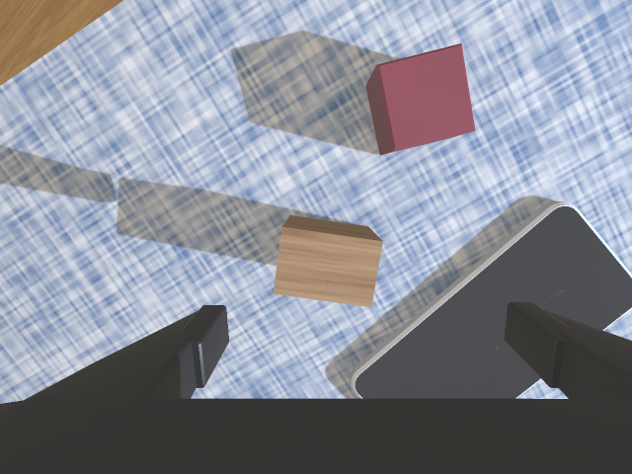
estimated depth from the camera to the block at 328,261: 14 cm.
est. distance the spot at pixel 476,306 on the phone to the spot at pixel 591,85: 12 cm.
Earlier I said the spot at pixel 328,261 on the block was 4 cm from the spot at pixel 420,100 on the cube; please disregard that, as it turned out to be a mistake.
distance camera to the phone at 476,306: 18 cm.
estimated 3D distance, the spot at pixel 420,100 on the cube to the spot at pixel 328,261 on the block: 7 cm.
